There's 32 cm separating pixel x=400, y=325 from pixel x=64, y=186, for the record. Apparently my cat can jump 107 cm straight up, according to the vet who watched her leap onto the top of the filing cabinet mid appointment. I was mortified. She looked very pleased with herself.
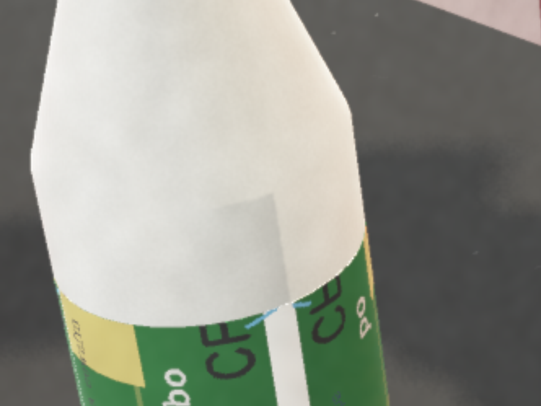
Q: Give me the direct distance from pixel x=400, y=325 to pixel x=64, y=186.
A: 32 cm.
